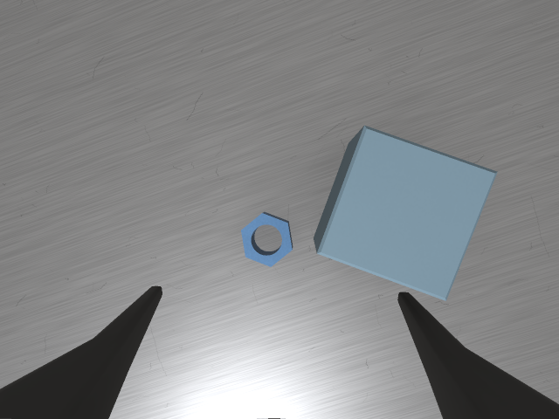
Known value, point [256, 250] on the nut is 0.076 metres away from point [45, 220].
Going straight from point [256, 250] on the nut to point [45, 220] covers 0.076 metres.
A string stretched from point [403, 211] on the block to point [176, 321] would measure 0.085 metres.
